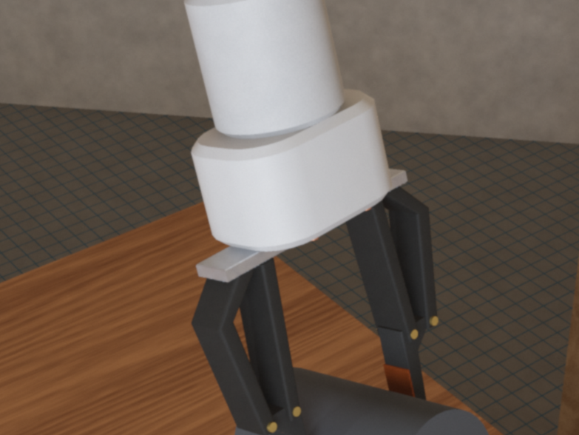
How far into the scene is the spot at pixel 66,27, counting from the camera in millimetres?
3208 millimeters
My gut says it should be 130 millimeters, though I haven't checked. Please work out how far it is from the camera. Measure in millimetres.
3208 millimeters
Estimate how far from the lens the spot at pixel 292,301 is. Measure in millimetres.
1449 millimeters
